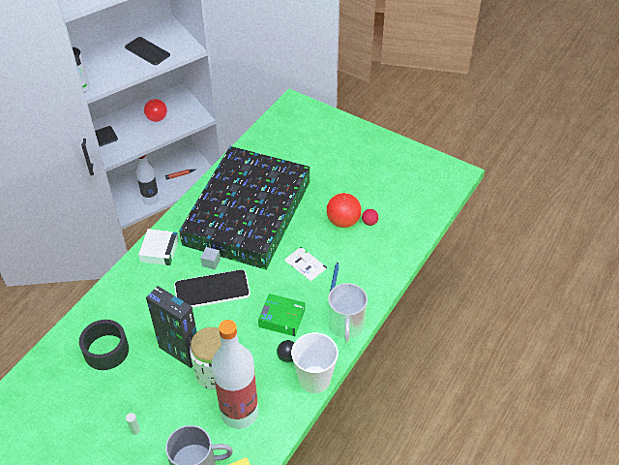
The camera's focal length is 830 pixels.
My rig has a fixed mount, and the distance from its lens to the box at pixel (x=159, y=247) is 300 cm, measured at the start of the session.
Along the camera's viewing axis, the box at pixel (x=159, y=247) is 300 cm out.
